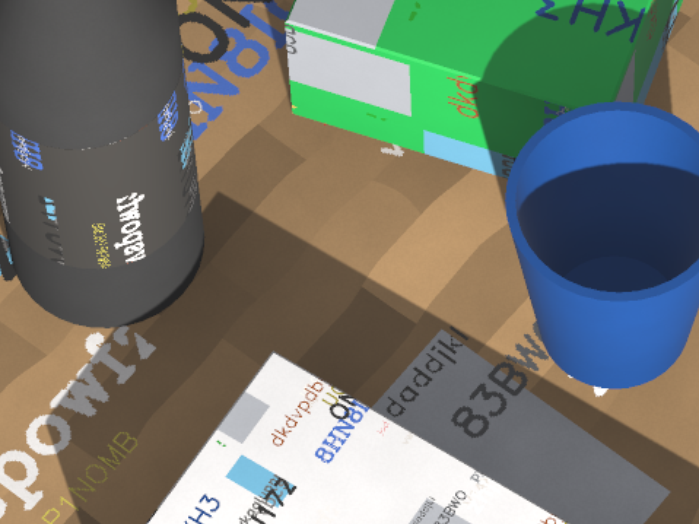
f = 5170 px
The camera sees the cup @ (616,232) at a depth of 1.58 m.
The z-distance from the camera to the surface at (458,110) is 1.58 m.
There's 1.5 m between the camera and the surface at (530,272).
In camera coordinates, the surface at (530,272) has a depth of 1.5 m.
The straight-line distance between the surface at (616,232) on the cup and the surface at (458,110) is 0.06 m.
